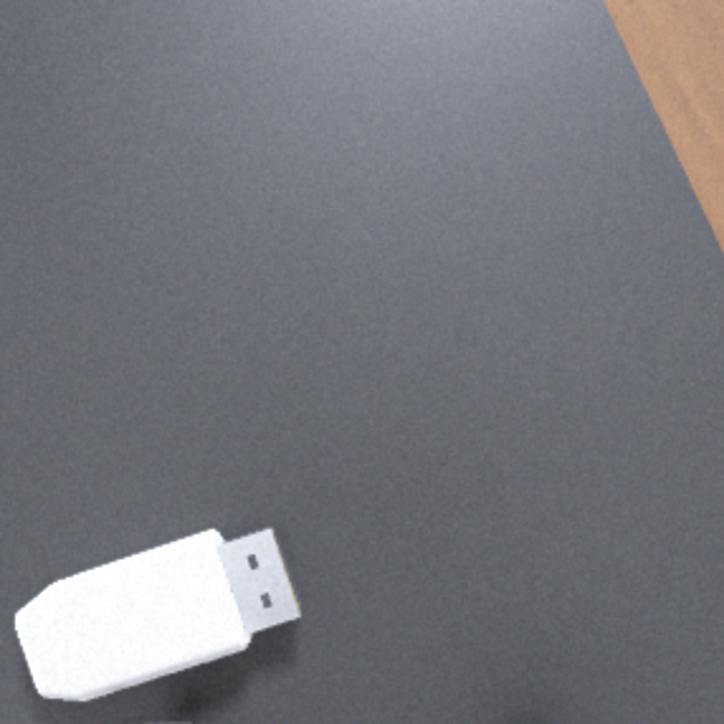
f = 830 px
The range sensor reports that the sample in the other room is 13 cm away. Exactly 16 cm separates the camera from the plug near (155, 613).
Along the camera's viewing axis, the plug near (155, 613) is 16 cm out.
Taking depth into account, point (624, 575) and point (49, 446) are 12.4 cm apart.
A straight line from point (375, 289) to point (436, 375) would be 2.2 cm long.
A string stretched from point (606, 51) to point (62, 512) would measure 14.9 cm.
